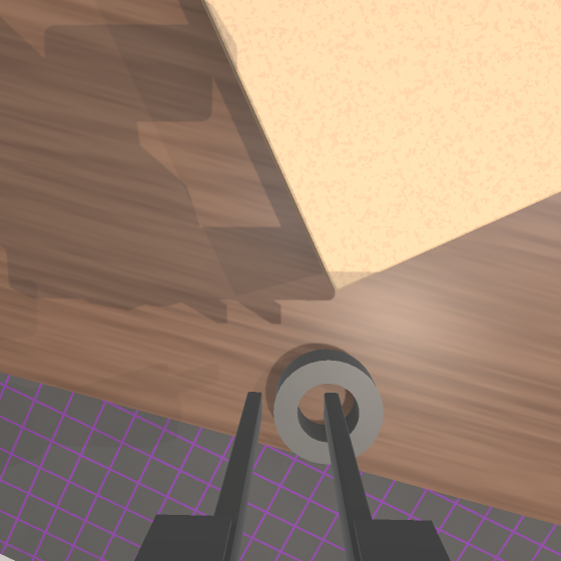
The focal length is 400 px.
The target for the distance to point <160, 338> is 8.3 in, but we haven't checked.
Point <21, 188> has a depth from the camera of 8.6 in.
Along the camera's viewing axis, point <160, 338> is 8.9 in out.
